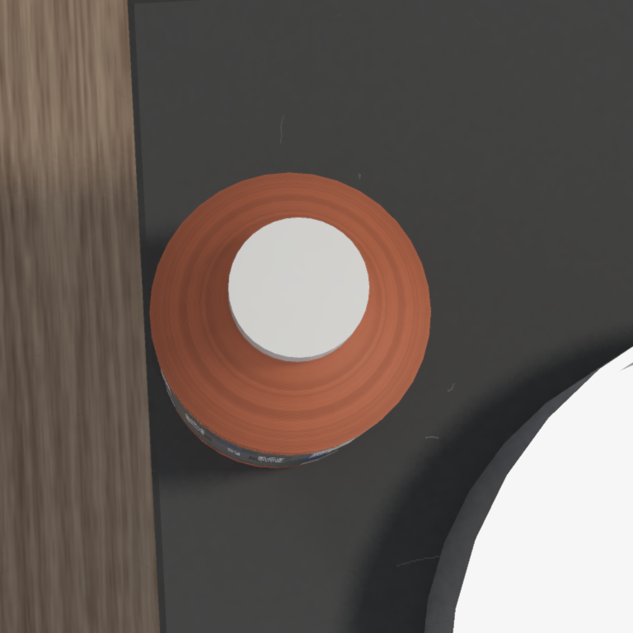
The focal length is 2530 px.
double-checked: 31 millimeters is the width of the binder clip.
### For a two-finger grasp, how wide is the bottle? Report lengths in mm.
about 66 millimeters

